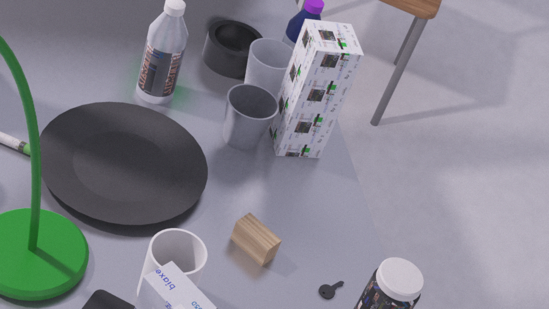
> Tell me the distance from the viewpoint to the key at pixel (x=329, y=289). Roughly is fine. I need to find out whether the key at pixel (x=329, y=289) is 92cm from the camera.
118cm
